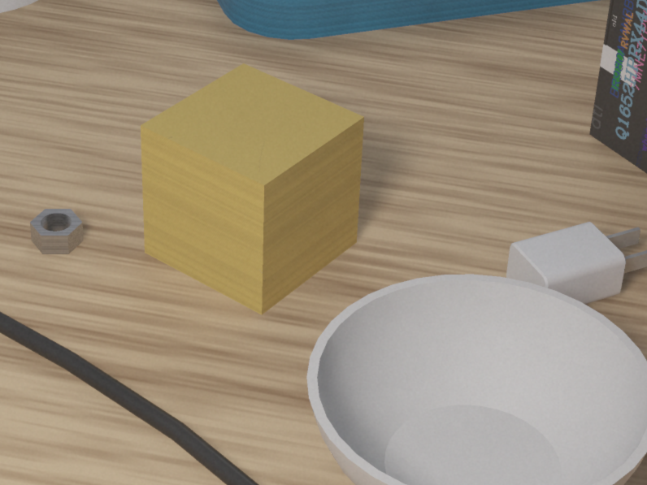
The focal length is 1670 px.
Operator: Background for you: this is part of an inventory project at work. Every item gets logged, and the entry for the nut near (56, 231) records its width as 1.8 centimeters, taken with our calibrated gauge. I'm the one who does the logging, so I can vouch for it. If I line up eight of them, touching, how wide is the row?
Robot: It works out to 14.4 centimeters.
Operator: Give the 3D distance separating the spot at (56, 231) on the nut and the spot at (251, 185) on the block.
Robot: A straight line from the spot at (56, 231) on the nut to the spot at (251, 185) on the block would be 8.7 centimeters long.
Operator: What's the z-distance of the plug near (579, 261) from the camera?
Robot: The z-distance from the camera to the plug near (579, 261) is 57.4 centimeters.
